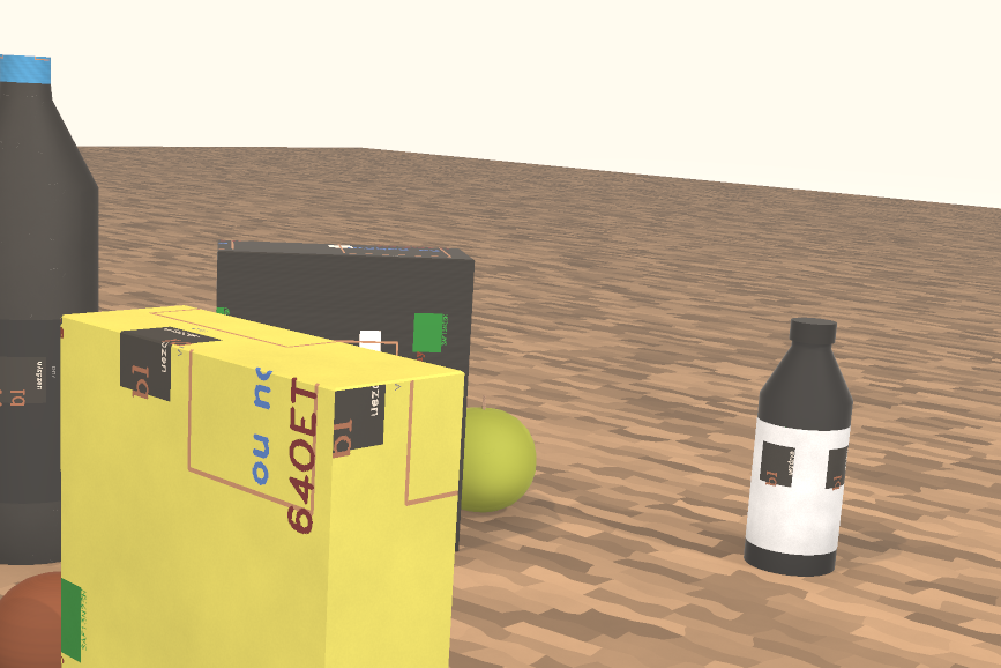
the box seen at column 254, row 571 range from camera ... 0.537 meters
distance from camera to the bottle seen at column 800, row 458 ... 0.992 meters
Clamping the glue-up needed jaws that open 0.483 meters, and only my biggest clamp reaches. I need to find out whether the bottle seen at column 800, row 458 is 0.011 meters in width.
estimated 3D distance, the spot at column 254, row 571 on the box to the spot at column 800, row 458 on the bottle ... 0.545 meters
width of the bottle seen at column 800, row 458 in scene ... 0.059 meters
